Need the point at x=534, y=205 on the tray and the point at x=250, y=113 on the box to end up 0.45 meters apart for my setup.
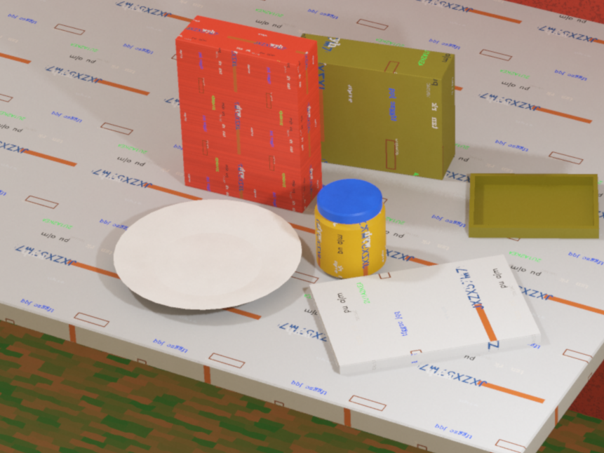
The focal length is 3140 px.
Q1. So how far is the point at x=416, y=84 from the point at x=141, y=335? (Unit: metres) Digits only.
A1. 0.48

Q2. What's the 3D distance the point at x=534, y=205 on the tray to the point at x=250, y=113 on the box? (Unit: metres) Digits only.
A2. 0.37

